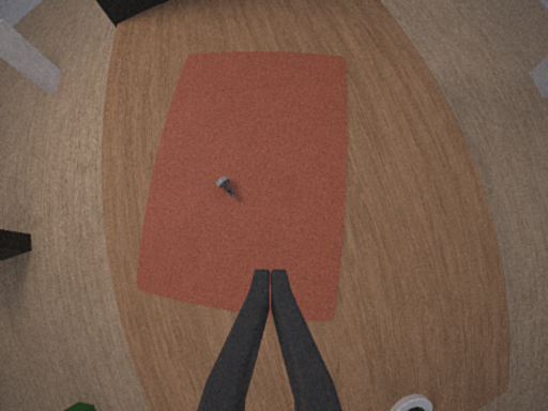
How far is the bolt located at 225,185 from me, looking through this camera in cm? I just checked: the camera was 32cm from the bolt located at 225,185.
32cm
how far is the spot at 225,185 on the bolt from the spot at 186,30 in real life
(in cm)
34cm
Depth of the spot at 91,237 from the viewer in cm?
85.2cm
